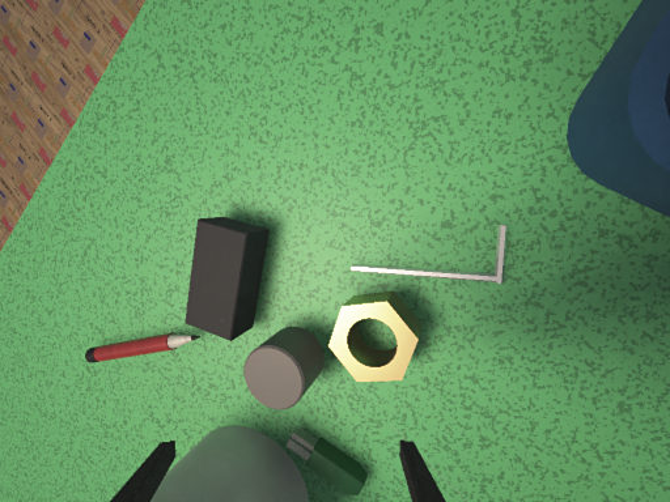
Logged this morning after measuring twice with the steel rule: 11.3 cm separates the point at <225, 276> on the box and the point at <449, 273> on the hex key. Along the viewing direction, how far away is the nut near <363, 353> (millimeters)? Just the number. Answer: 181
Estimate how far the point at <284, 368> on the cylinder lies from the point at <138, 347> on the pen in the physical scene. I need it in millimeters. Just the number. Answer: 118
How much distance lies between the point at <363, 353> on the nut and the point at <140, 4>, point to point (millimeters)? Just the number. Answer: 1270
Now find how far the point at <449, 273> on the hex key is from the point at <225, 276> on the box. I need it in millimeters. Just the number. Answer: 113
